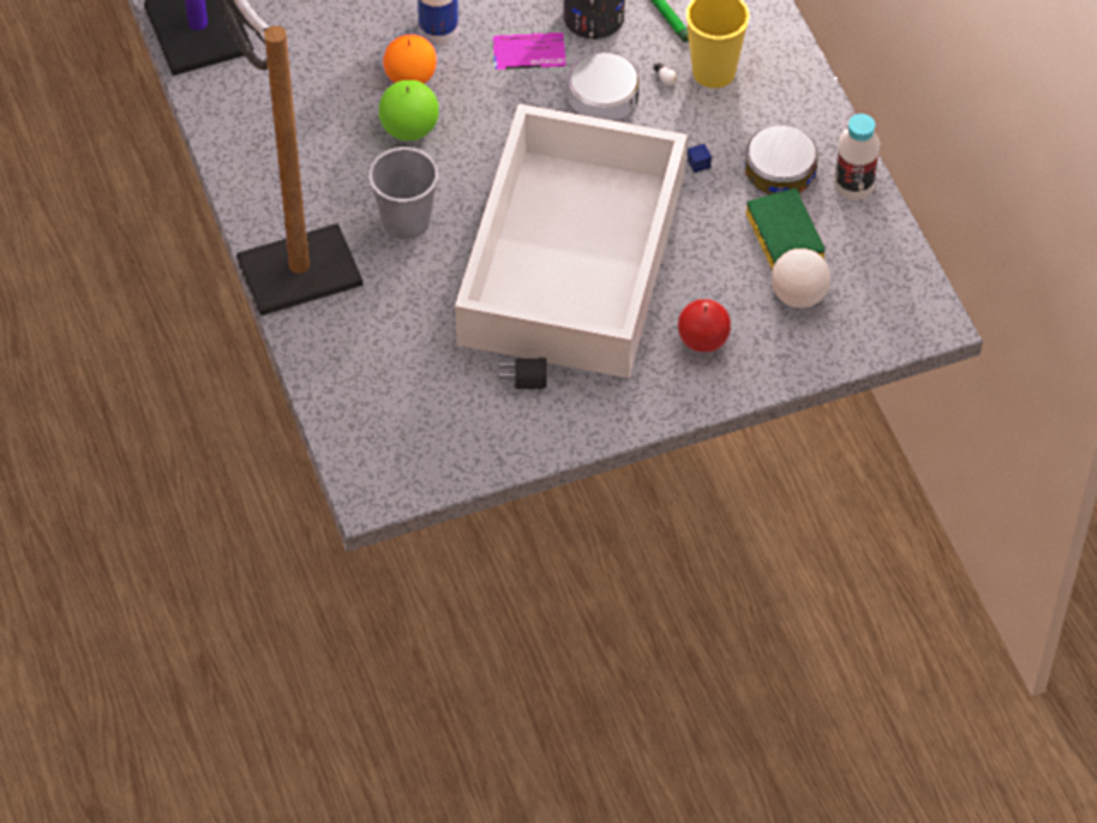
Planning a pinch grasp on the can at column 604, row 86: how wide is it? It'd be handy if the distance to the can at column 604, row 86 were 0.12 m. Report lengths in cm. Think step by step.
Distance: about 377.4 cm
Edge pixels: (568, 87), (638, 87)
Span in the image = 638 - 568 = 70 px
Focal length: about 3180 px
Real span = distance * span in the image / focal length = 377.4 * 70 / 3180 = 8.3 cm
